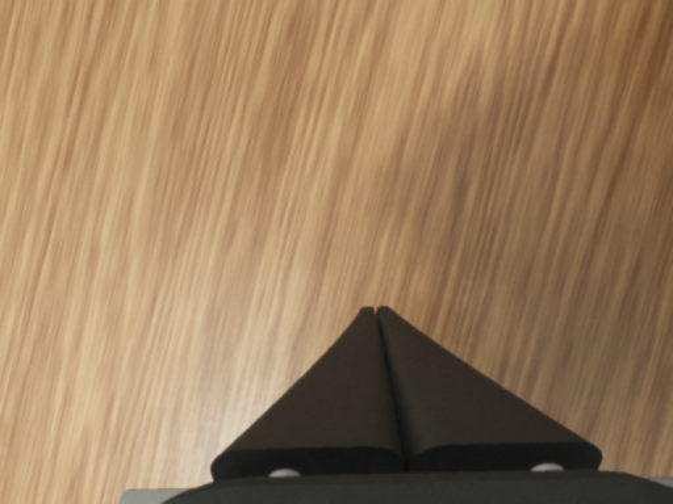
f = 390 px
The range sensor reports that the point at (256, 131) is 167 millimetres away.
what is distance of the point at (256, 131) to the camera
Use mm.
167 millimetres.
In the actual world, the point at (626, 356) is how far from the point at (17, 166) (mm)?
274 millimetres.
